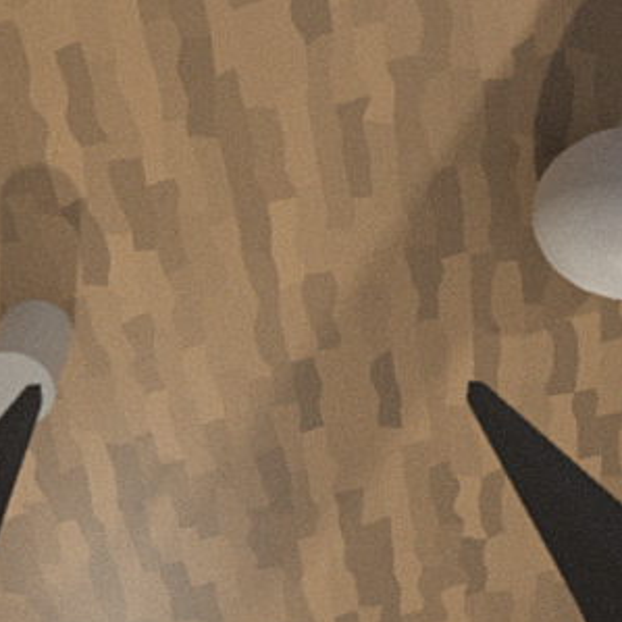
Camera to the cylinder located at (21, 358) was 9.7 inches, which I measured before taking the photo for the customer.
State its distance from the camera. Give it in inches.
9.7 inches.

